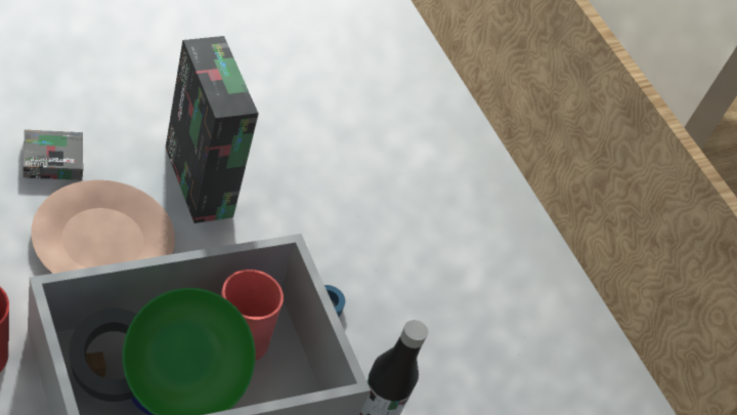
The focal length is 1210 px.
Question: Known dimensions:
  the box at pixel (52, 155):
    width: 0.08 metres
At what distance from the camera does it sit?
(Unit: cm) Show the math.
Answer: Physical size = 8.0 cm (as stated)
Opposite edges: (24, 153), (82, 156)
Apparent size = sqrt((82 - 24)**2 + (156 - 153)**2) = 58 px
Depth = focal length * physical size / apparent size = 1210 * 8.0 / 58 = 166.9 cm
